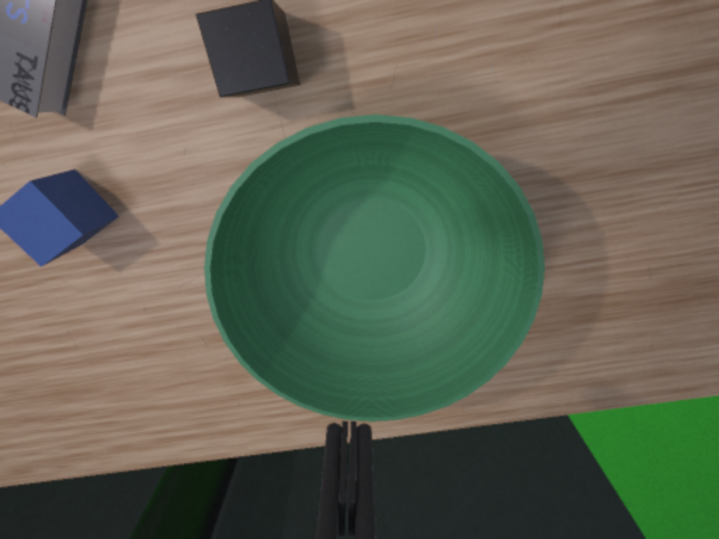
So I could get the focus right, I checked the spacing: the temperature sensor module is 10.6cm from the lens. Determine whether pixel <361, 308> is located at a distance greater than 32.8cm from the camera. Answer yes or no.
No
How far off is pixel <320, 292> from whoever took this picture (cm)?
26.5
